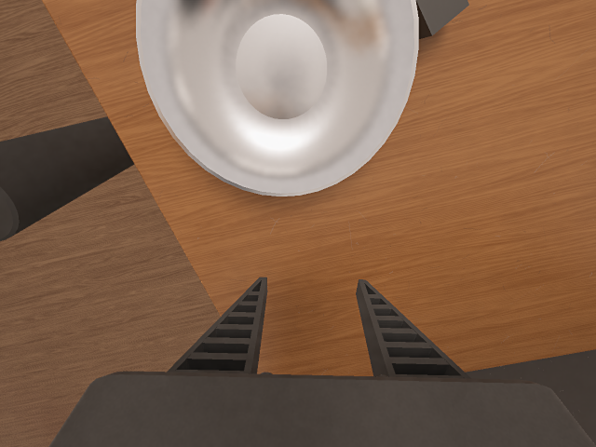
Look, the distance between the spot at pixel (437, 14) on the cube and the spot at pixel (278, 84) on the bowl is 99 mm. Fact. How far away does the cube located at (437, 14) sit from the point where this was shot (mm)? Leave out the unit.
149
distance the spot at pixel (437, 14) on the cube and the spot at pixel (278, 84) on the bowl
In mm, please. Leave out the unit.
99
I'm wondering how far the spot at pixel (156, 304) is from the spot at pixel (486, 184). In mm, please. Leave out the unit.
1295
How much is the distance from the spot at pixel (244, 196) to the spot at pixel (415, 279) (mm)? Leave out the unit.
193
